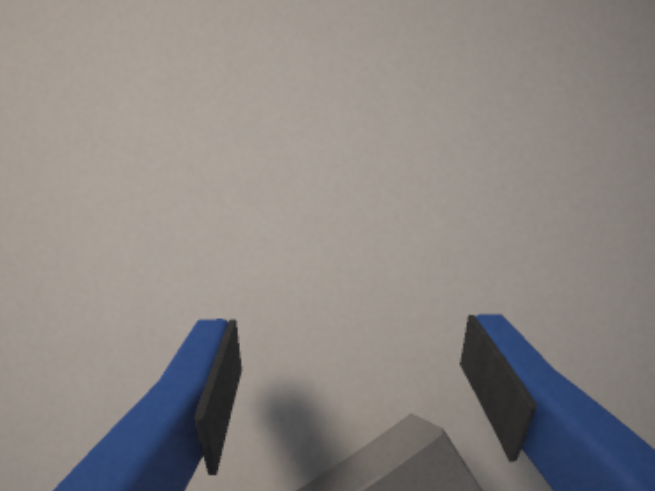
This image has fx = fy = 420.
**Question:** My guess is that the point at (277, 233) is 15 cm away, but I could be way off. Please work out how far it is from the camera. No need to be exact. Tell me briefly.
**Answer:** The depth of the point at (277, 233) is 13 cm.

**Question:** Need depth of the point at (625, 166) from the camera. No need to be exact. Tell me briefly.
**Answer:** Seen from the camera, the point at (625, 166) lies at a depth of 15 cm.

